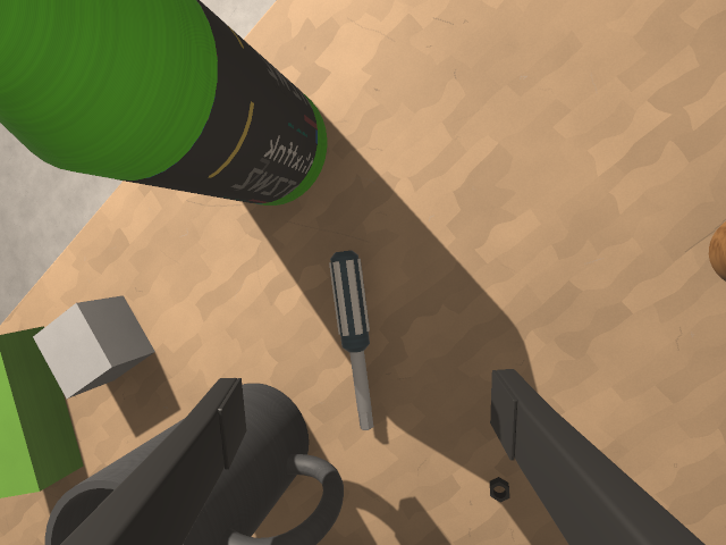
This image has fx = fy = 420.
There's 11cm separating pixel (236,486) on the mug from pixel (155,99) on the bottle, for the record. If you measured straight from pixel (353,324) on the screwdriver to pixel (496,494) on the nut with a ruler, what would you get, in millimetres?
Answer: 85 mm
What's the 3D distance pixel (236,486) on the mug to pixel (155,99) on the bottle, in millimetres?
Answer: 110 mm
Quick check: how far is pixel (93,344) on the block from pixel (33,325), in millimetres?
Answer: 69 mm
